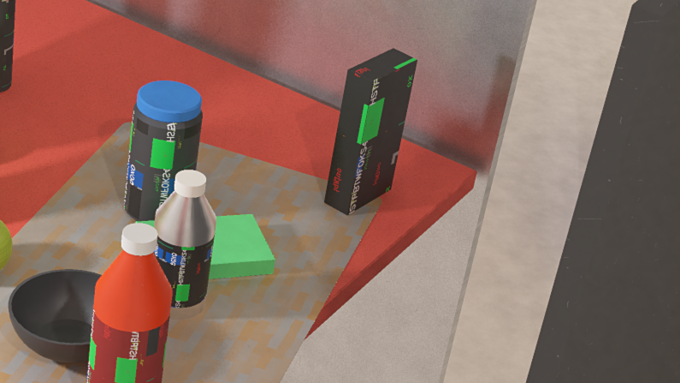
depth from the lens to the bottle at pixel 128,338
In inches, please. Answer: 51.4 inches
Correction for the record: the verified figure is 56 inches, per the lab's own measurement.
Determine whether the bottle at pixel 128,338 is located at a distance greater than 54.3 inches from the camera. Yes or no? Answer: yes
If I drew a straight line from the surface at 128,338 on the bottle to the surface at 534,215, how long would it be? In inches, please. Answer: 94.8 inches
